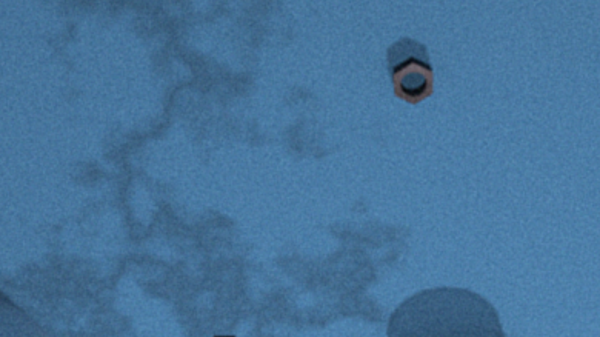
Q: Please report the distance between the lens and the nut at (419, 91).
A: Roughly 0.218 m.
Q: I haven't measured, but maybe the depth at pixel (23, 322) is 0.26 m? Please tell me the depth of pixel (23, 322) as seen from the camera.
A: Roughly 0.283 m.
